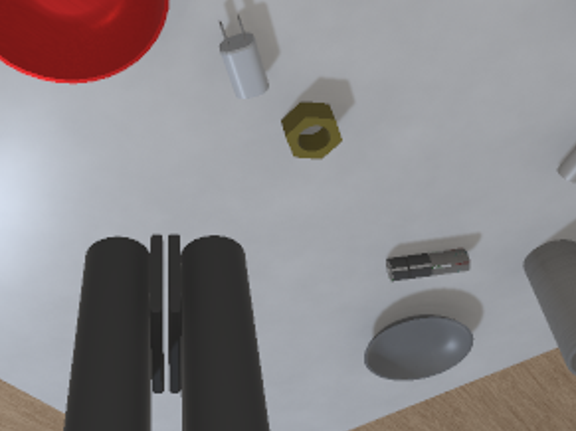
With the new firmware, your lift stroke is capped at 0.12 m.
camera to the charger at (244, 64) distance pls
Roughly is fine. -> Roughly 0.41 m from the viewpoint.
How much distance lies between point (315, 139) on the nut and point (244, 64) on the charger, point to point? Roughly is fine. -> approx 0.1 m
